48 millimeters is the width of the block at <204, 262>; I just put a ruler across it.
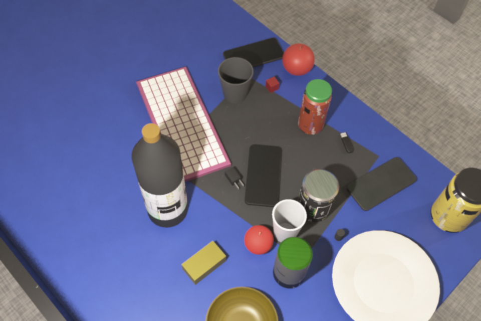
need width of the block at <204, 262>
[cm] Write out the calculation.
Actual size = 4.8 cm (as stated)
No estimate is needed, so the answer is 4.8 cm.
